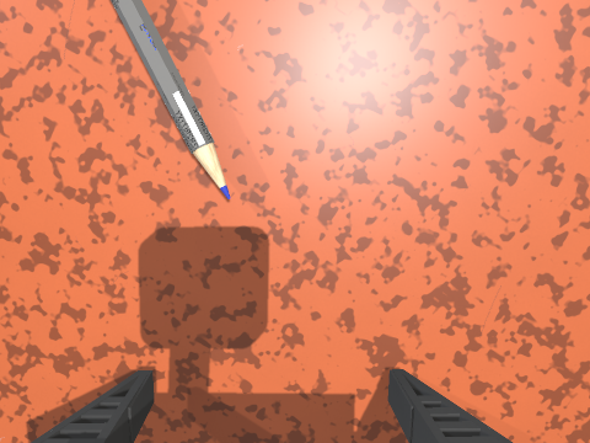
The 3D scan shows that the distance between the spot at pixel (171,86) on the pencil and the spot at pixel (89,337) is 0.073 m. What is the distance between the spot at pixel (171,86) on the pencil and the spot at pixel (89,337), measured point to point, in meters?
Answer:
0.073 m
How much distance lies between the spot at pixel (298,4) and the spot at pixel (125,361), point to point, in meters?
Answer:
0.106 m
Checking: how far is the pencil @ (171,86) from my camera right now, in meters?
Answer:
0.081 m
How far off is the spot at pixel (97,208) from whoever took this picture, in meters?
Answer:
0.091 m
